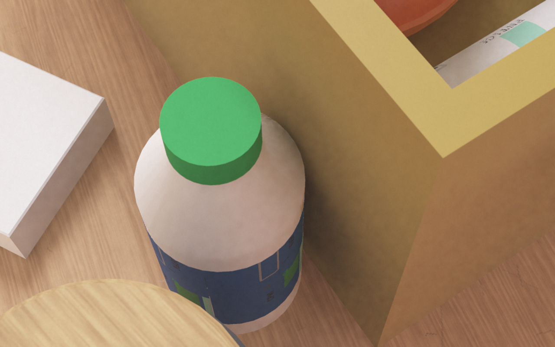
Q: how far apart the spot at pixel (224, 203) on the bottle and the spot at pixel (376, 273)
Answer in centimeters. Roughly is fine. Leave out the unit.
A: 6
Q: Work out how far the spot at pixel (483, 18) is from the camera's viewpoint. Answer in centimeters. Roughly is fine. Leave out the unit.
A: 42
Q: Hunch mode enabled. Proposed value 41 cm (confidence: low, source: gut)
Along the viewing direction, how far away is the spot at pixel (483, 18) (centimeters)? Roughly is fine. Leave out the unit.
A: 42
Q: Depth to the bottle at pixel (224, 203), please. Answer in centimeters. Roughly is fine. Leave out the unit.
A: 27
